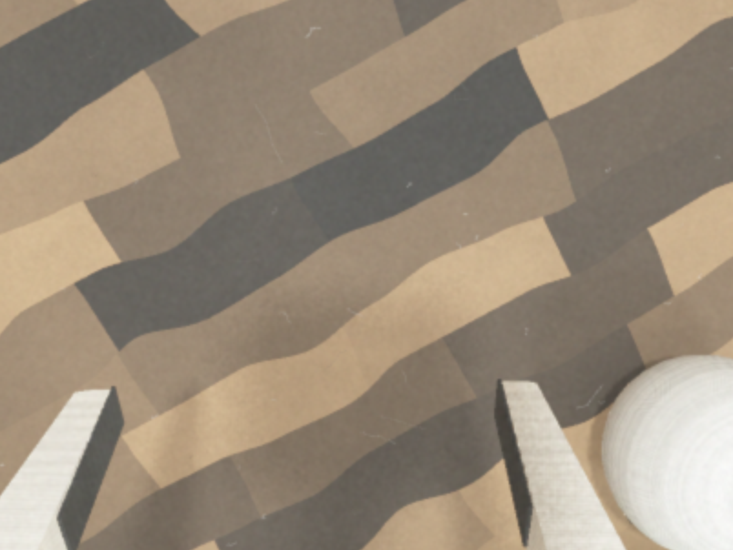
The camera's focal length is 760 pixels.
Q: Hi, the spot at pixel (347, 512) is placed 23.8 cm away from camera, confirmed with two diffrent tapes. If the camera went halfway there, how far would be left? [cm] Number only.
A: 11.9
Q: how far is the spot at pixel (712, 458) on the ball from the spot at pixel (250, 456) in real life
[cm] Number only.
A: 13
